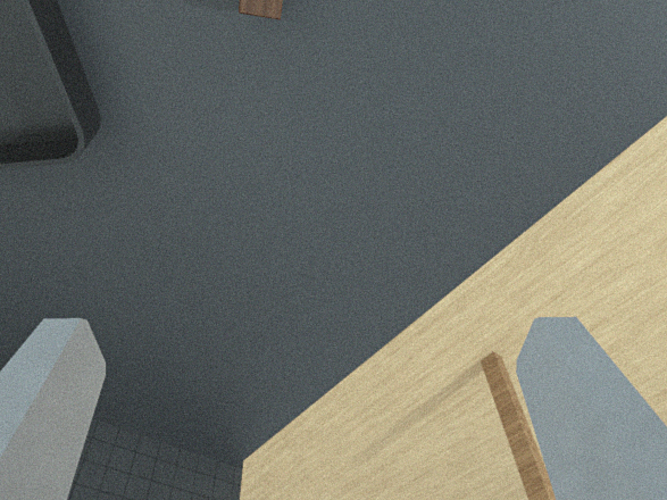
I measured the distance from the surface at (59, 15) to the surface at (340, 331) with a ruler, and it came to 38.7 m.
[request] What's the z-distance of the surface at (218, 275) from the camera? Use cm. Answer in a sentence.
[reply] It's about 49.8 cm away.
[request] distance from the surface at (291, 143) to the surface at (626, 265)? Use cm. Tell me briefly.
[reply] Roughly 156.8 cm in a straight line.
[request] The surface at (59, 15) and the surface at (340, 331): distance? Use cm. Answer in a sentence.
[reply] About 38.7 cm, going by the photo. Is 38.7 m a typo?
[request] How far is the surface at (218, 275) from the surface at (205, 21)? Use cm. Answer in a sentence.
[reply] That's roughly 23.9 cm.
